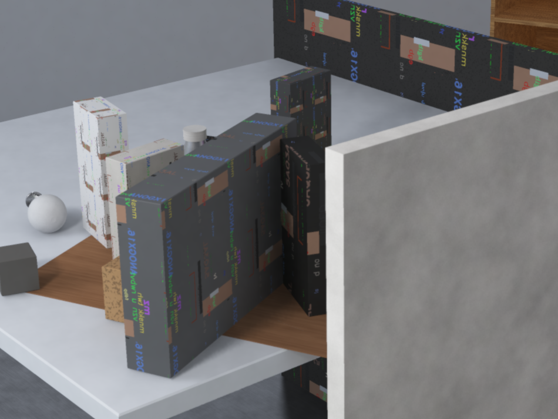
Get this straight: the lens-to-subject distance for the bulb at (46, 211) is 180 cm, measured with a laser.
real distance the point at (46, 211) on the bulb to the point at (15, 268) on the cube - 17.7 cm.
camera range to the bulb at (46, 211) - 180 cm.
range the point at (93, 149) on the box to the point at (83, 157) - 4.6 cm.
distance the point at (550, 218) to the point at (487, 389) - 15.4 cm.
